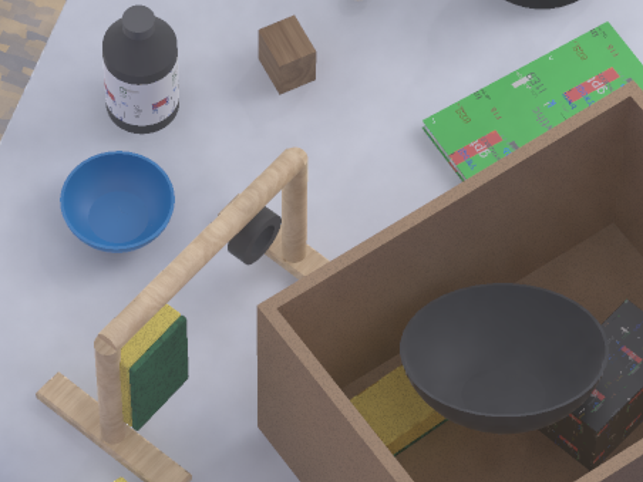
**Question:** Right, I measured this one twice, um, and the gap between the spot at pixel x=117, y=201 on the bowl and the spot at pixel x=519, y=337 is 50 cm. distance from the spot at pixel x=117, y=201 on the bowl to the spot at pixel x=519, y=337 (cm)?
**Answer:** 50 cm.

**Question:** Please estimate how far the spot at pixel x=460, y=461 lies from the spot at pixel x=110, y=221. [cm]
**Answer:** Approximately 49 cm.

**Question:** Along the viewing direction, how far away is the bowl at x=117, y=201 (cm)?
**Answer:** Approximately 476 cm.

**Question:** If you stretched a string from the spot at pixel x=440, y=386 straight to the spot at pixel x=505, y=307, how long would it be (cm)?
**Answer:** Approximately 12 cm.

